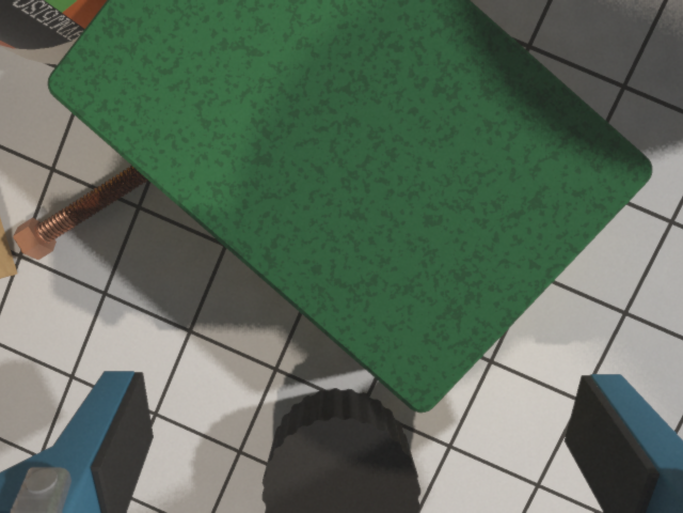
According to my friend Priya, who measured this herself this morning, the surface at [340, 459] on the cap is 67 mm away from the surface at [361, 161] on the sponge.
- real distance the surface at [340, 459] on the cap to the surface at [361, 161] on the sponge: 67 mm.
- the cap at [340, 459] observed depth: 126 mm.
